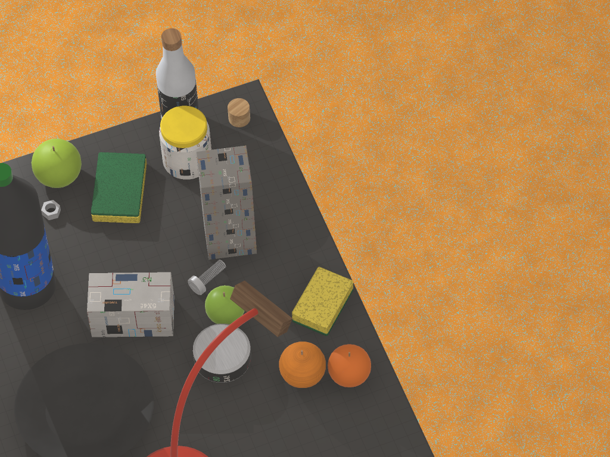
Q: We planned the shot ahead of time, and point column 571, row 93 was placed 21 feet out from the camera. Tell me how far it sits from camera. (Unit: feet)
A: 21 feet
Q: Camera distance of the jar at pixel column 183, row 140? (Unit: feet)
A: 17 feet
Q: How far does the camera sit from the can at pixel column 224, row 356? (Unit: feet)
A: 16 feet
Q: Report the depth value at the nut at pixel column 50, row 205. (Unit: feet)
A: 17 feet
